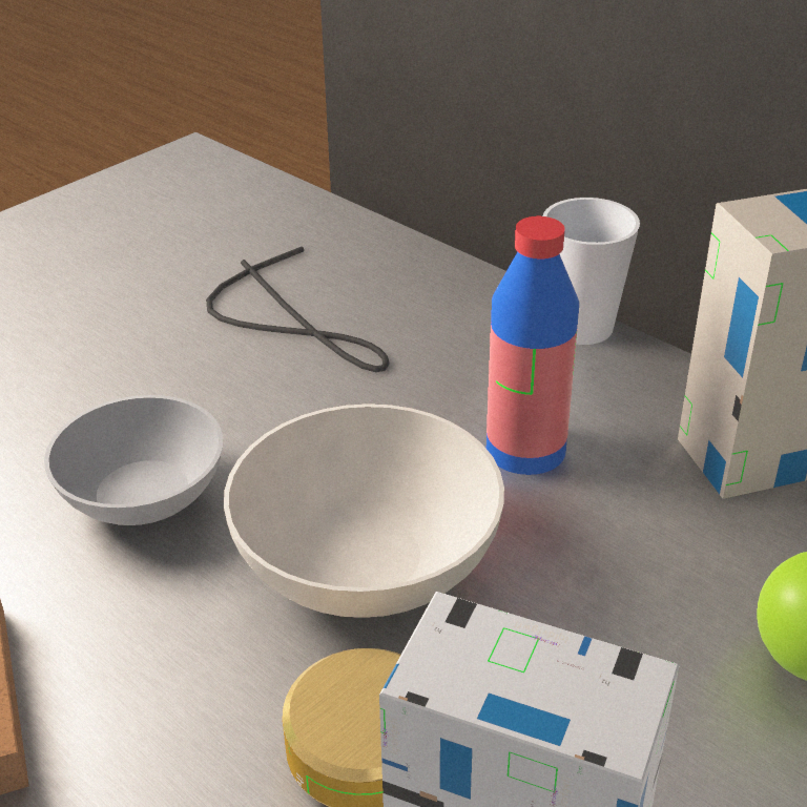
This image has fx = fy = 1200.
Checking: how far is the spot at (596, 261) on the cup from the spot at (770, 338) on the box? 193 mm
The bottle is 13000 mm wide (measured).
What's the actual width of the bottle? That 13000 mm doesn't fit this picture. I'd estimate 55 mm.
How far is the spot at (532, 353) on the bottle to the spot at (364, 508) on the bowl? 149 mm
